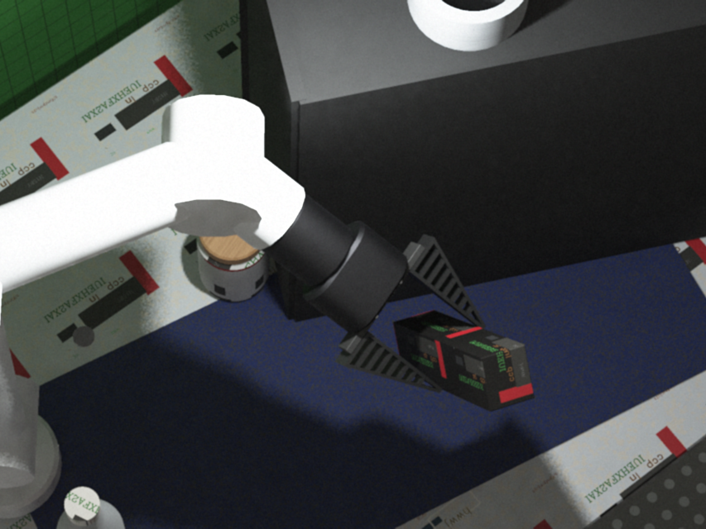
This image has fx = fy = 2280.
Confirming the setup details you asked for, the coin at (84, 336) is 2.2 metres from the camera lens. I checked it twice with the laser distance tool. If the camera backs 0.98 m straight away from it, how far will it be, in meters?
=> 3.18
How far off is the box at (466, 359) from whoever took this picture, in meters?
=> 1.79
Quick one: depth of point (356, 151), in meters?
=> 1.86
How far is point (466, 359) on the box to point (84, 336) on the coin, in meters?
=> 0.54
